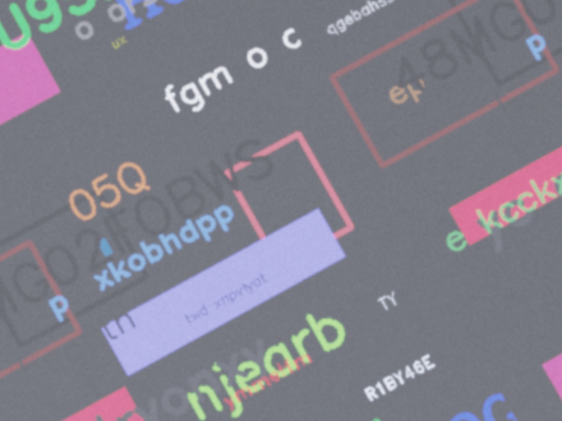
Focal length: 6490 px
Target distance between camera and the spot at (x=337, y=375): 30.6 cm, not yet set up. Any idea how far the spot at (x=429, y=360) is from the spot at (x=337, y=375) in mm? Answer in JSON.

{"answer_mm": 10}

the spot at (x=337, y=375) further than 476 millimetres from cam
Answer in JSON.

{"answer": true}

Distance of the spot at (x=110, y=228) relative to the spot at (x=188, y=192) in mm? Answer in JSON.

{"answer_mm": 10}

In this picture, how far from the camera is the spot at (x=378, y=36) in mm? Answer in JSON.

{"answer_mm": 723}

